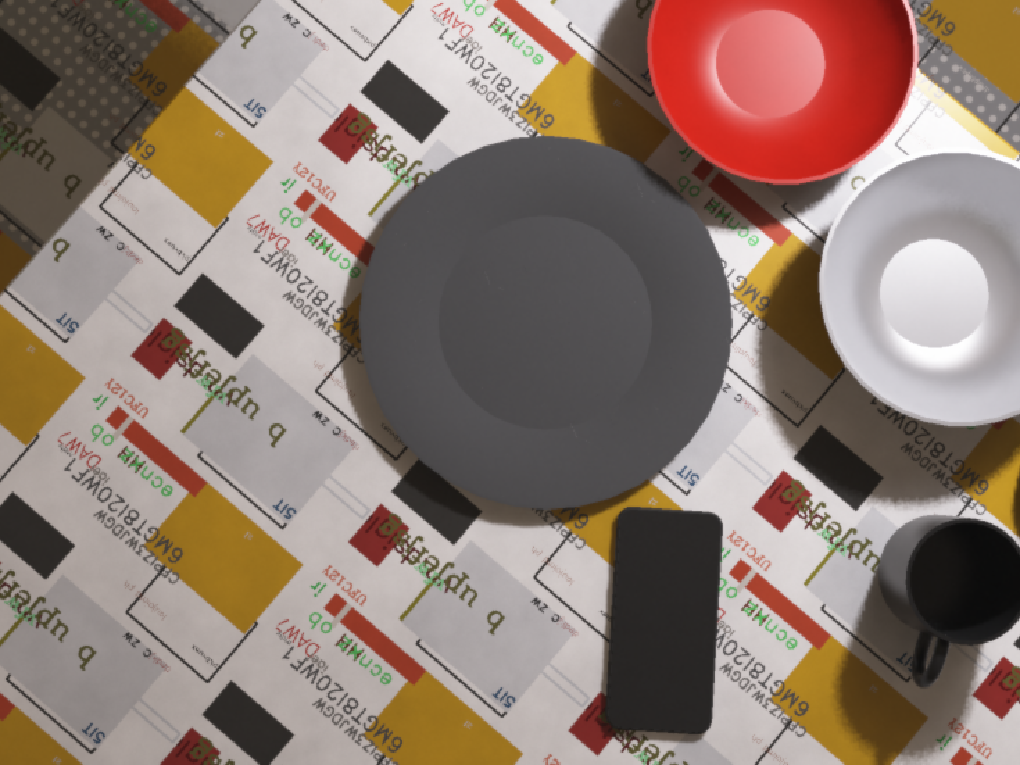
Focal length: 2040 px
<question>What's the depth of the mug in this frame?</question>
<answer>Roughly 147 centimeters from the viewpoint.</answer>
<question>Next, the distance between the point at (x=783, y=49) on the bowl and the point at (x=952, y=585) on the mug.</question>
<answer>approx 41 centimeters</answer>
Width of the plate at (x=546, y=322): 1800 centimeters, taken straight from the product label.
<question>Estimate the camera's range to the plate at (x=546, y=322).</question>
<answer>Its depth is about 148 centimeters.</answer>
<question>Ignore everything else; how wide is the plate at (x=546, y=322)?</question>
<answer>About 27 centimeters, going by the photo. Is 1800 centimeters a typo?</answer>
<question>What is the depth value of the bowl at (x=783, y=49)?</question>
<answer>150 centimeters.</answer>
